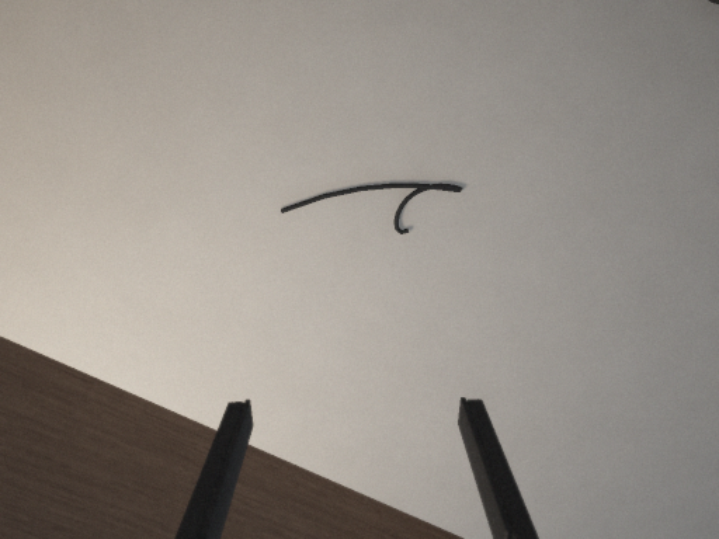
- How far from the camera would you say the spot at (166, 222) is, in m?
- 0.391 metres
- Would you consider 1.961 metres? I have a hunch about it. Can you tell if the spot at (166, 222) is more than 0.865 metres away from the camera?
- no
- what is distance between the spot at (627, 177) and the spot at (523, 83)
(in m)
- 0.127 metres
